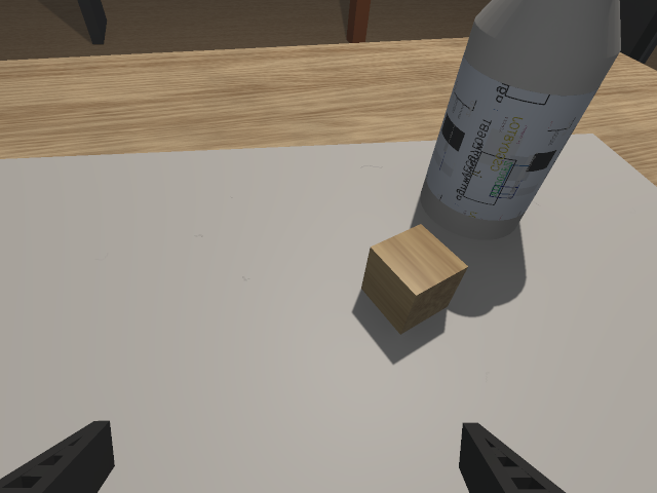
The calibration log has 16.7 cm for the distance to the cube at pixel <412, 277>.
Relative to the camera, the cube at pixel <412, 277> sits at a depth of 16.7 cm.
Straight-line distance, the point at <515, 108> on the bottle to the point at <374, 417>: 14.8 cm.
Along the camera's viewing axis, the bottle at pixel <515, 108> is 17.4 cm out.
